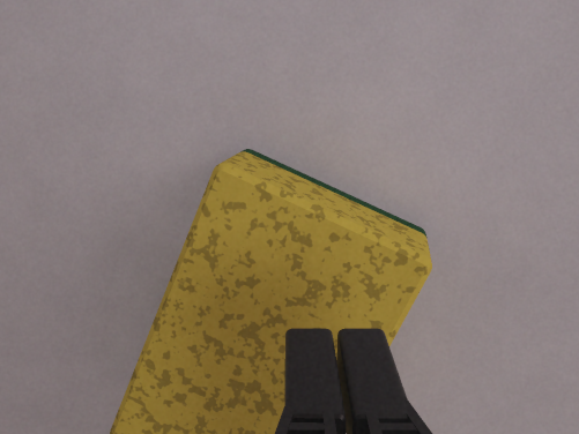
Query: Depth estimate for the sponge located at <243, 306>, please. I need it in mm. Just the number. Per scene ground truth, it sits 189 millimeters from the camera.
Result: 189
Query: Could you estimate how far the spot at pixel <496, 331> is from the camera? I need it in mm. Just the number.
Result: 214
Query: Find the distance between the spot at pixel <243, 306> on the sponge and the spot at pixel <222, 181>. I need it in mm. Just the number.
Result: 41
